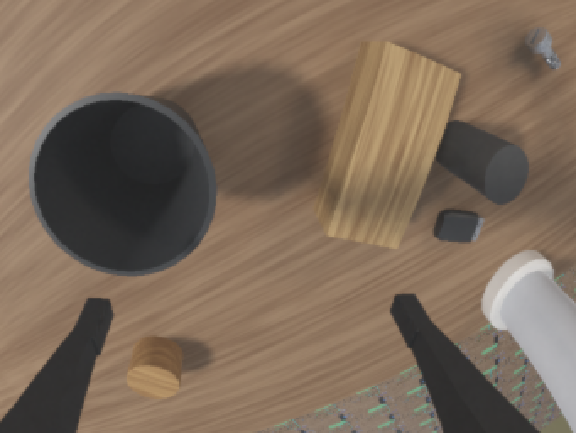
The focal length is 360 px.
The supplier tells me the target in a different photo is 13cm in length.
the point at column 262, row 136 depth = 22.7cm.
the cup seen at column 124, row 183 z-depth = 21cm.
